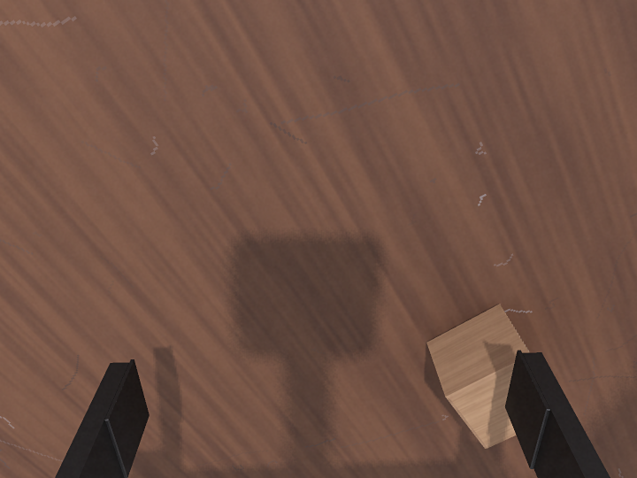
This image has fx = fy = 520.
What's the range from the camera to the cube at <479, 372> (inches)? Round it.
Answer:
6 inches
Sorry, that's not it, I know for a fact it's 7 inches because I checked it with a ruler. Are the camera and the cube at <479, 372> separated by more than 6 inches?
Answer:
yes
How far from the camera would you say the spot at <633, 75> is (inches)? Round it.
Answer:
6 inches
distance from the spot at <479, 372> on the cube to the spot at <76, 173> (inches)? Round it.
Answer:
6 inches
